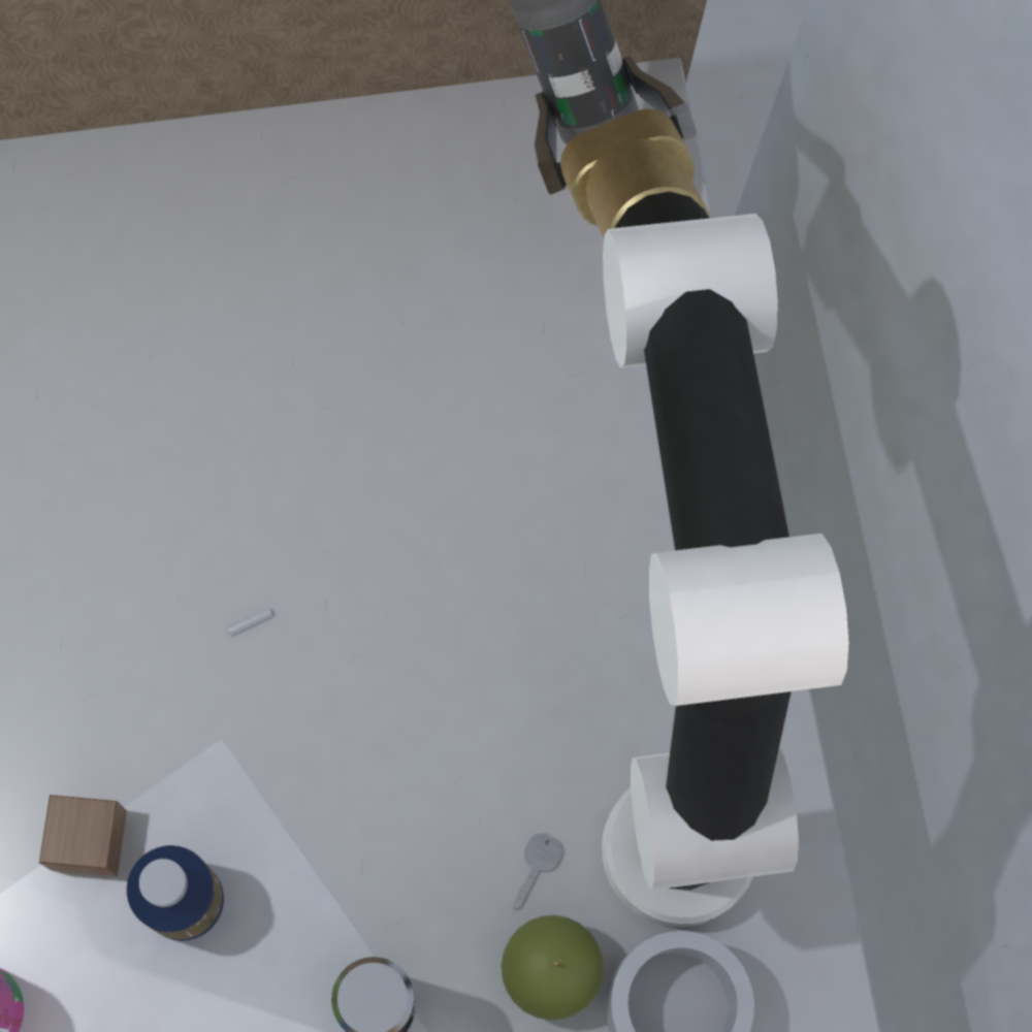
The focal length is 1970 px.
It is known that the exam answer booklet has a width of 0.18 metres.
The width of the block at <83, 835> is 0.05 metres.
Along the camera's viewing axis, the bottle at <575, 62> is 1.4 metres out.
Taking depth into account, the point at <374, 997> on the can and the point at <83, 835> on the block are 0.25 metres apart.
